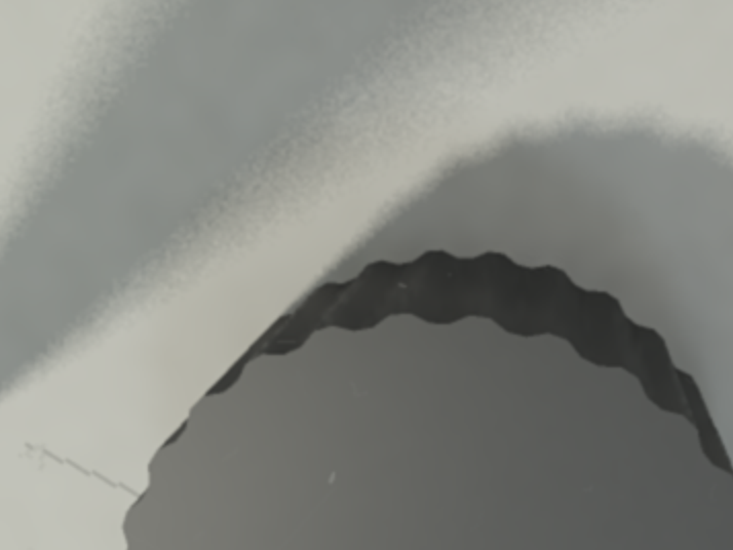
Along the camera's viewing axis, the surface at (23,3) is 0.099 meters out.
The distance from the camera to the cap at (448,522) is 0.08 meters.
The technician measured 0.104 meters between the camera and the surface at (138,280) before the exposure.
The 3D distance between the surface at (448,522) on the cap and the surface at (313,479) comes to 0.011 meters.
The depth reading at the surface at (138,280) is 0.104 meters.
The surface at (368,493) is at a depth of 0.08 meters.
